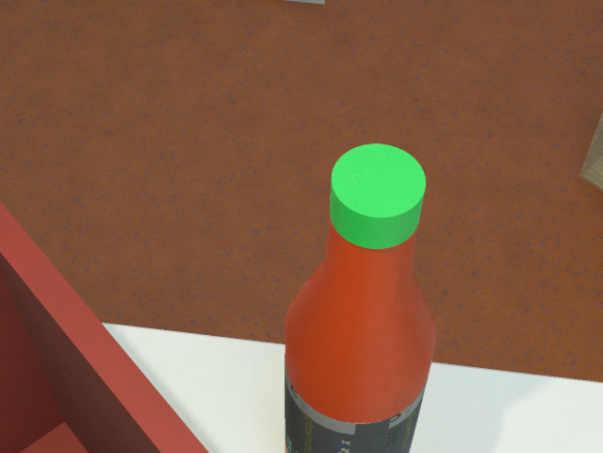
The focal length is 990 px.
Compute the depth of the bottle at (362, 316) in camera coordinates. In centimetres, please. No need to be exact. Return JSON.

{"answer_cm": 35}

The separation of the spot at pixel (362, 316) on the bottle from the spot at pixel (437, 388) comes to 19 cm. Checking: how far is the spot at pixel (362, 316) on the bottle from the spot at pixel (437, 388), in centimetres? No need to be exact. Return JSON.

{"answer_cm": 19}

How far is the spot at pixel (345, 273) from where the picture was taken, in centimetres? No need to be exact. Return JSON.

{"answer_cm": 33}

